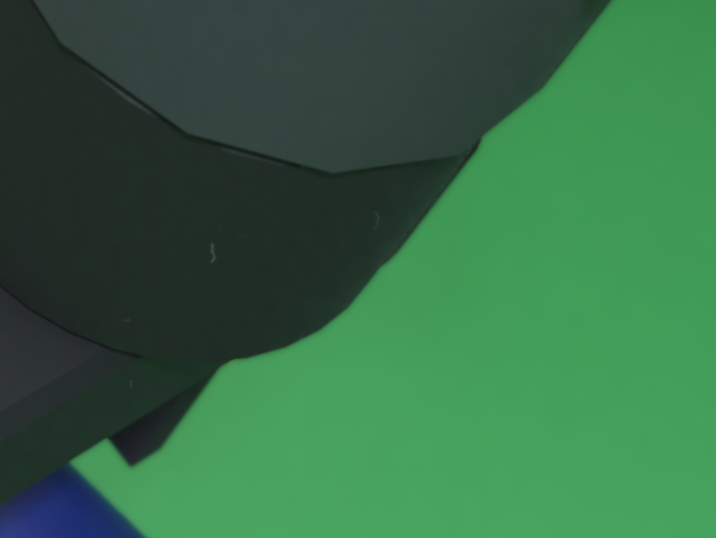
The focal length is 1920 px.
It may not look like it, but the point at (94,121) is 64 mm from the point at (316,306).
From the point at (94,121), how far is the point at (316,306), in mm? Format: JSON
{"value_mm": 64}

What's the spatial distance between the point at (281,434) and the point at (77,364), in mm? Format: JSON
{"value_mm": 1445}

